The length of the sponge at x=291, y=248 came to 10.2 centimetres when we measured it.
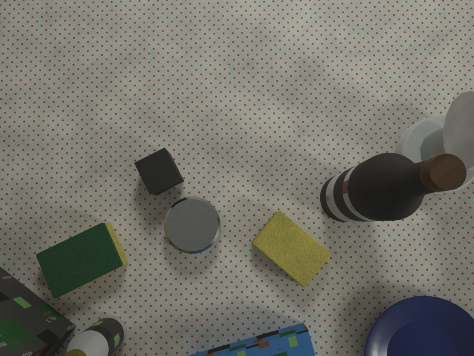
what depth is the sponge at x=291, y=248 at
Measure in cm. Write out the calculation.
Physical size ≈ 10.2 cm (given)
Edge pixels: (264, 226), (318, 271)
Size in the image = √((318 - 264)² + (271 - 226)²) = 70 px
Focal length ≈ 380 px
Depth = focal length · physical size / size in the image = 380 · 10.2 / 70 = 55.4 cm
